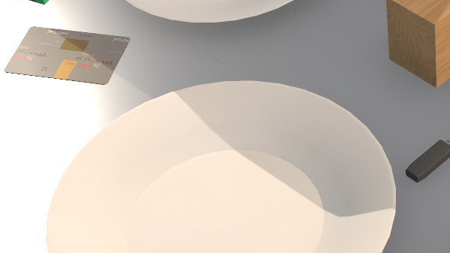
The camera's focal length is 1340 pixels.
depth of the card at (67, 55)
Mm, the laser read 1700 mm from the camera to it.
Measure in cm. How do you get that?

Depth ≈ 170.0 cm (as stated)
There's nothing to calculate: the depth is 170.0 cm.
